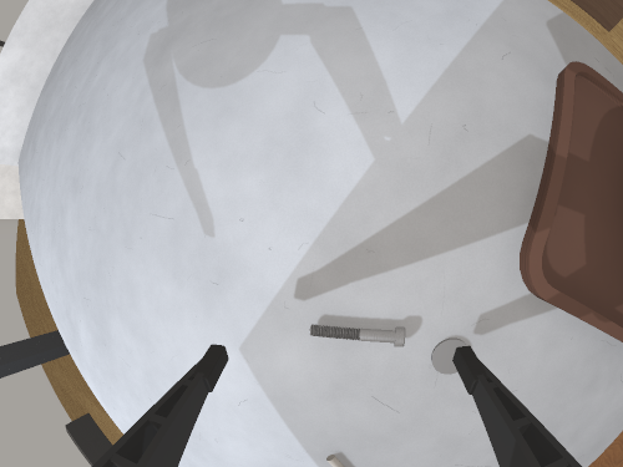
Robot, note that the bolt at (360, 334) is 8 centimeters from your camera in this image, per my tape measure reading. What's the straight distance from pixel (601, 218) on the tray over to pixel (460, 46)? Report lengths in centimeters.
8.6cm
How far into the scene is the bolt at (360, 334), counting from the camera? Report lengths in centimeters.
8cm
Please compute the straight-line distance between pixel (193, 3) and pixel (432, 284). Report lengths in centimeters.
21.4cm
